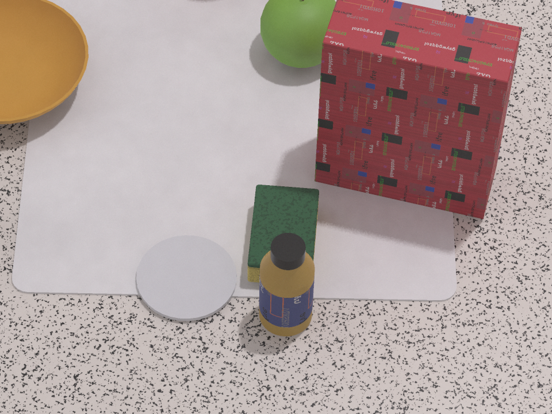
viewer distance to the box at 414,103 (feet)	5
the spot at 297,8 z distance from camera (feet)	6
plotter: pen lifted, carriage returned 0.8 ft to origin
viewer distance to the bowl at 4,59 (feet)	6
